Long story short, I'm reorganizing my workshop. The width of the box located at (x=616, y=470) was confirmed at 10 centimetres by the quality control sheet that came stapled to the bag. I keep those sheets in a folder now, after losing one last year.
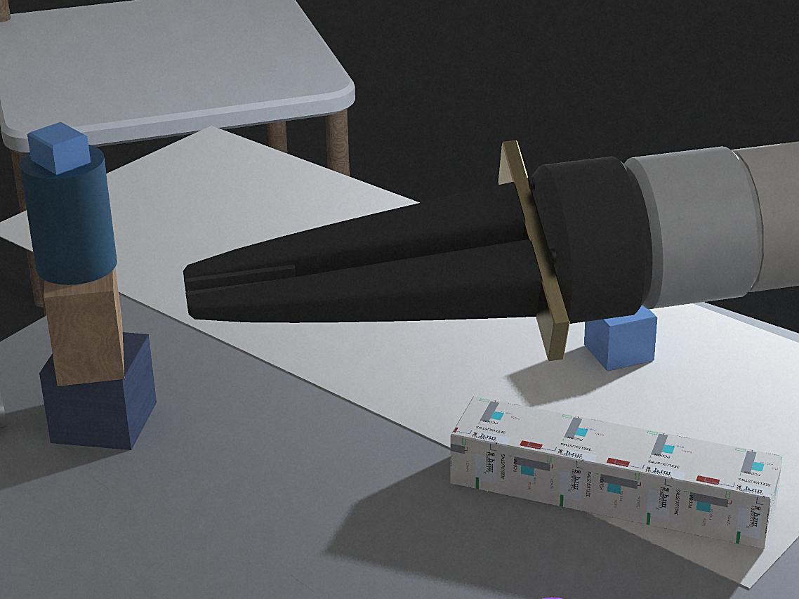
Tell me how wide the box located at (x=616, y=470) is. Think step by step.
Actual span ≈ 10.0 cm (given)
Answer: 10.0 cm
